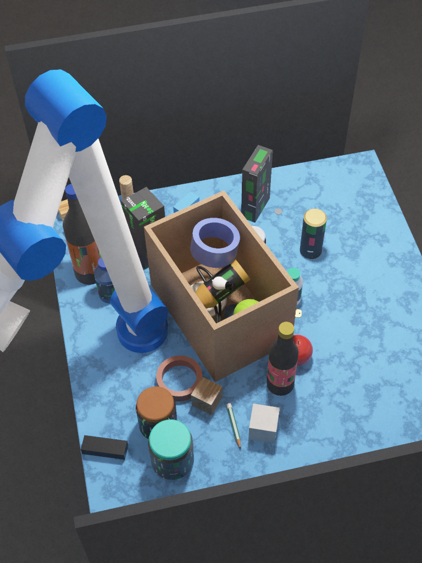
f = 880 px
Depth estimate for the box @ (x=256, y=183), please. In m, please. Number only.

2.04

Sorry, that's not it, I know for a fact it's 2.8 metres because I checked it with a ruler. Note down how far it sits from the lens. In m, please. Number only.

2.8

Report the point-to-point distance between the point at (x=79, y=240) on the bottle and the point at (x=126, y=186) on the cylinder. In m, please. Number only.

0.37

